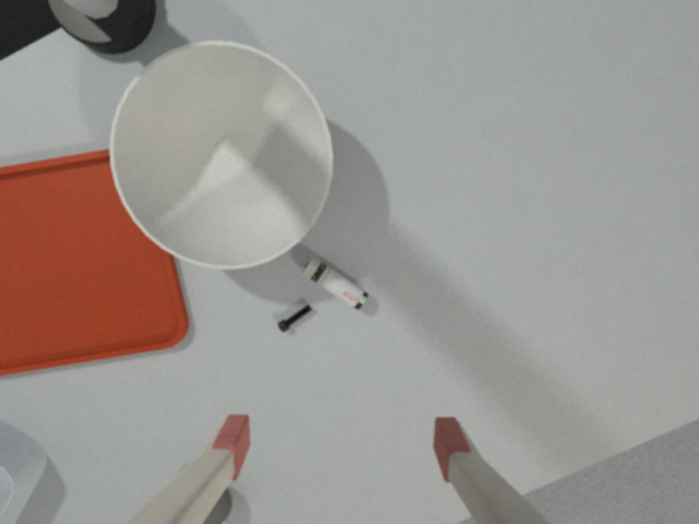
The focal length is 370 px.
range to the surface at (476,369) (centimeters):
41
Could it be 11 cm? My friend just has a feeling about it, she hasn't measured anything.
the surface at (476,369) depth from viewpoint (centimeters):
41
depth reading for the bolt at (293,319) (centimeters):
39
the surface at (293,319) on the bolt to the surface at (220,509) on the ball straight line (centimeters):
22
